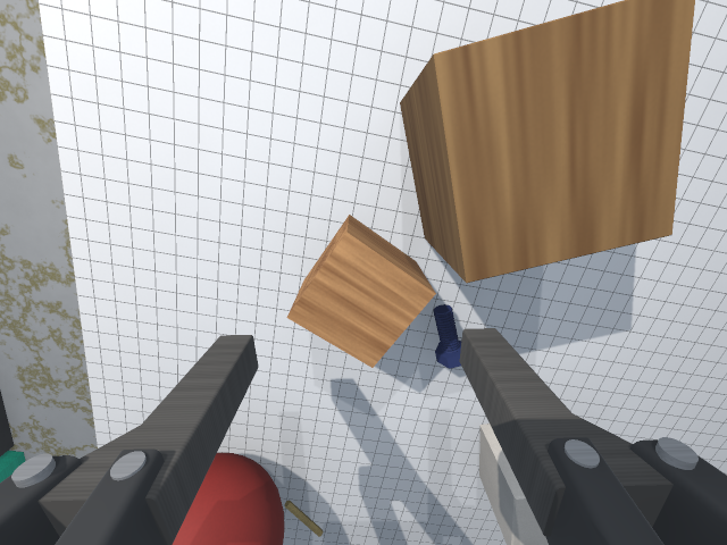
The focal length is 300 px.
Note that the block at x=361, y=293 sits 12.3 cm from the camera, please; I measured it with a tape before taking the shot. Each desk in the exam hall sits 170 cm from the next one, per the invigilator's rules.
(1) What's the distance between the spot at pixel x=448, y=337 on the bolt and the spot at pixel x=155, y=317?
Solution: Approximately 16.6 cm.
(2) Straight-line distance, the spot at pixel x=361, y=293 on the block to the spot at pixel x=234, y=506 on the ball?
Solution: Approximately 13.4 cm.
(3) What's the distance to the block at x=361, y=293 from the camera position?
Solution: 12.3 cm.
